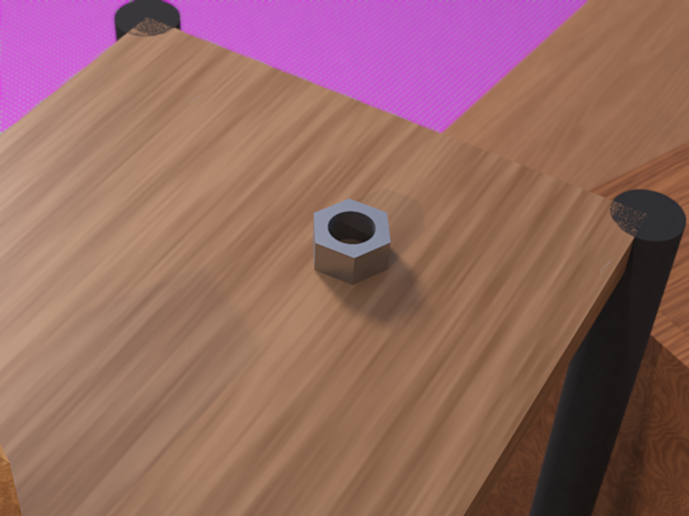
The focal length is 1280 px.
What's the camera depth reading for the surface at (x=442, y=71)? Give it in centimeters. ~242.5 centimeters
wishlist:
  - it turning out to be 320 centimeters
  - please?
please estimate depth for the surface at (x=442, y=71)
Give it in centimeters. ~242.5 centimeters
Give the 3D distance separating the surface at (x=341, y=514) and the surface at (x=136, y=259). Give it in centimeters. ~9.3 centimeters
